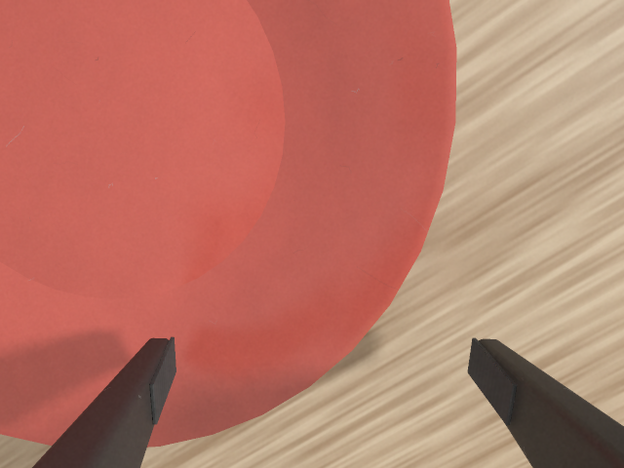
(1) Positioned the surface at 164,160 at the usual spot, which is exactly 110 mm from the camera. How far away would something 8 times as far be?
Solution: It works out to 880 mm.
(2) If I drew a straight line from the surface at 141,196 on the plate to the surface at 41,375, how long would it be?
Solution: I get 56 mm.
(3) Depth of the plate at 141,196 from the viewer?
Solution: The camera is 112 mm from the plate at 141,196.
